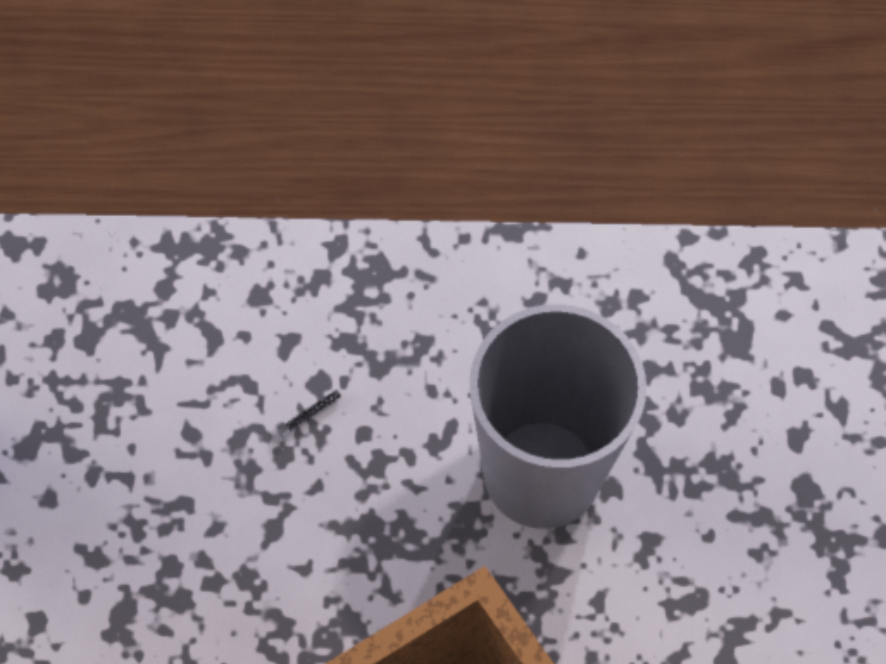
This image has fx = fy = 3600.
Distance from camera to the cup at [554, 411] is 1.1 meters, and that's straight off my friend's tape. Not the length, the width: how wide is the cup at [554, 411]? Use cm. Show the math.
Distance = 110.0 cm (given)
Endpoints: (471, 370), (619, 452)
Apparent size = √((619 - 471)² + (452 - 370)²) = 169 px
Actual size = distance × apparent size / focal length = 110.0 × 169 / 3600 = 5.2 cm
